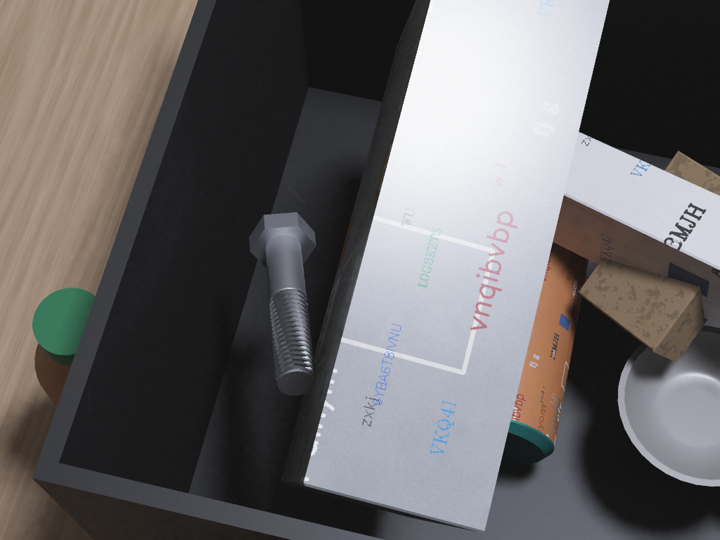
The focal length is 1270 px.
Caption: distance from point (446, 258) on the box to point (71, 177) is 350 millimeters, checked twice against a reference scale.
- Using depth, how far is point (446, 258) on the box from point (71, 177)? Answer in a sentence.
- I get 350 millimeters.
